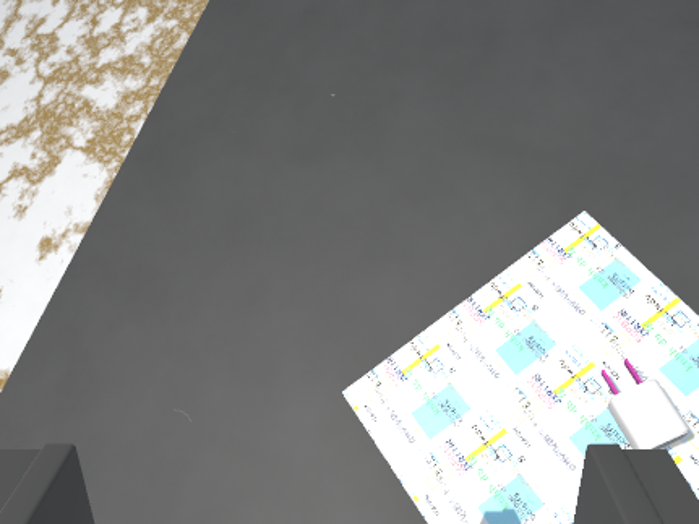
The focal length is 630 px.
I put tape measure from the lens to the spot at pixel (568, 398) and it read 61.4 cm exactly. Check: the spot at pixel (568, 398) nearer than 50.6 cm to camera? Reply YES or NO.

NO

